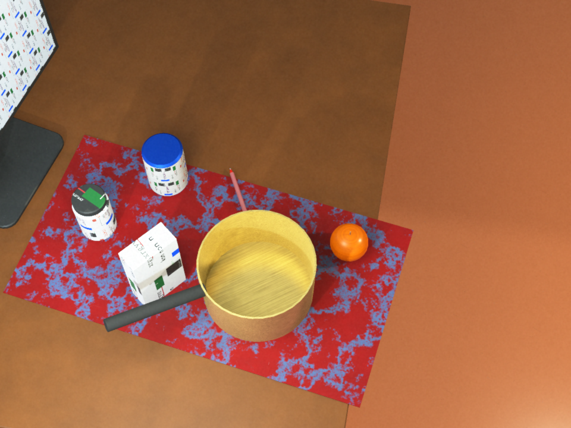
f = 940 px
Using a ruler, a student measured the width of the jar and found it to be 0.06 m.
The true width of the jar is 0.06 m.
